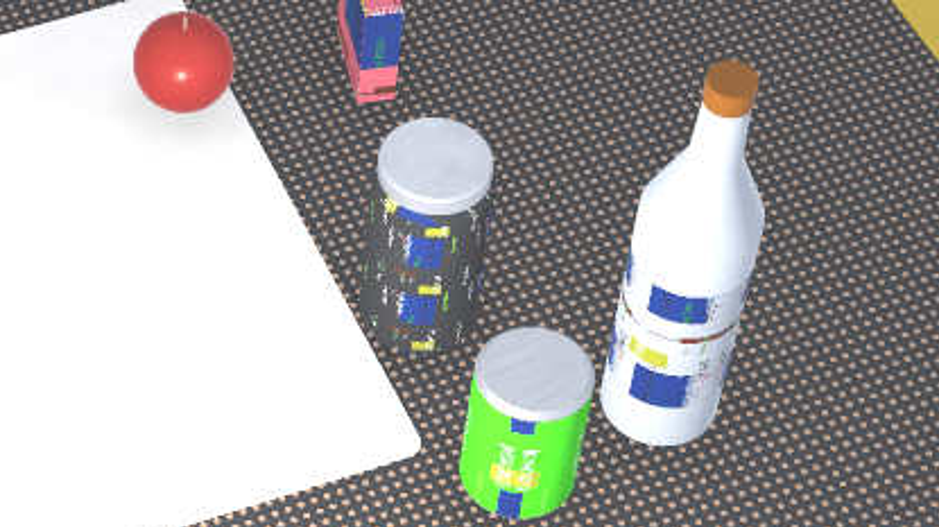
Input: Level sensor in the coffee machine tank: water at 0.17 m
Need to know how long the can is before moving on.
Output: 0.12 m
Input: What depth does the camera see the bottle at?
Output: 1.88 m
